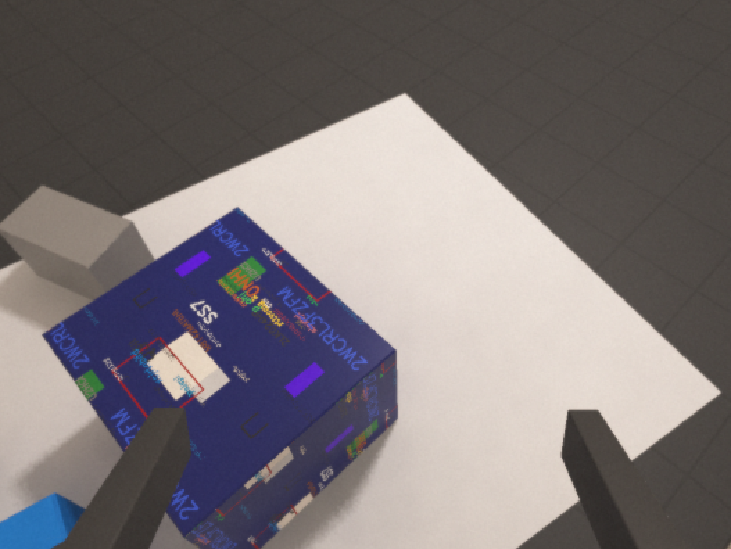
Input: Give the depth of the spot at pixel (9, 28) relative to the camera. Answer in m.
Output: 0.517 metres
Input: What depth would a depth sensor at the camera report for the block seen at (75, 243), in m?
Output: 0.311 metres
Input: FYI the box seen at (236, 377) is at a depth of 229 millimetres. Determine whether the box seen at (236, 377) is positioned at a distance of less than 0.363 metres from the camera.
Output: yes
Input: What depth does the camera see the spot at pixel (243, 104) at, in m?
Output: 0.442 metres
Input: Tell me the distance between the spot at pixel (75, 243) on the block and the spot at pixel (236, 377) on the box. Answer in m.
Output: 0.142 metres
